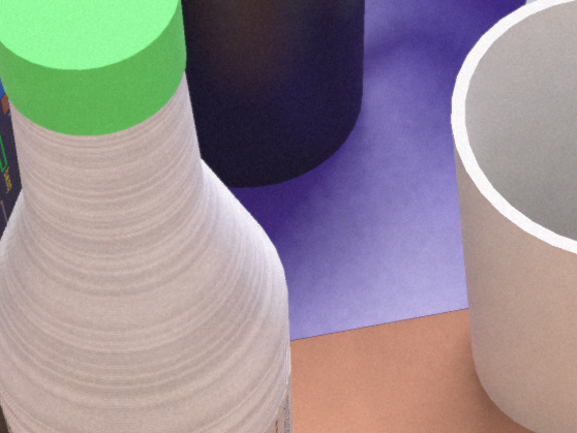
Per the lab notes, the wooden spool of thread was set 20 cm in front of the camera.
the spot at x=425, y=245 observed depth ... 53 cm
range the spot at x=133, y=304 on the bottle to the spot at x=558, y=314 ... 14 cm
